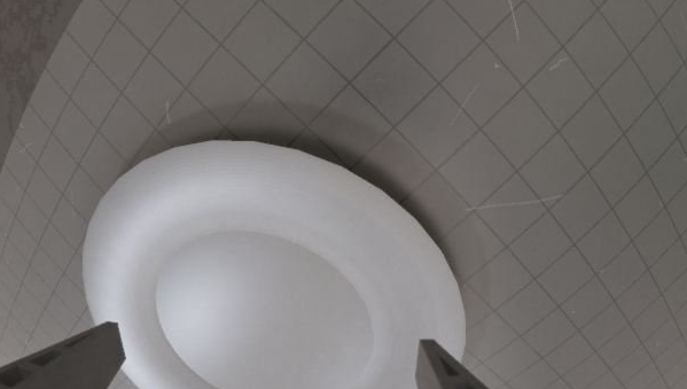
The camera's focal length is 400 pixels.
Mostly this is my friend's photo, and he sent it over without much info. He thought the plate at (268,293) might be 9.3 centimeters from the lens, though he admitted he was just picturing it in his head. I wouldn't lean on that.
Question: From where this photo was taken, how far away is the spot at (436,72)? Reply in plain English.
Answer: The camera sees the spot at (436,72) at a depth of 18.3 centimeters.

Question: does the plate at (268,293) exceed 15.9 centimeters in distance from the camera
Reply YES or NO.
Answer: YES

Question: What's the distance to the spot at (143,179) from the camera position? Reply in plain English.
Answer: The distance between the lens and the spot at (143,179) is 20 centimeters.

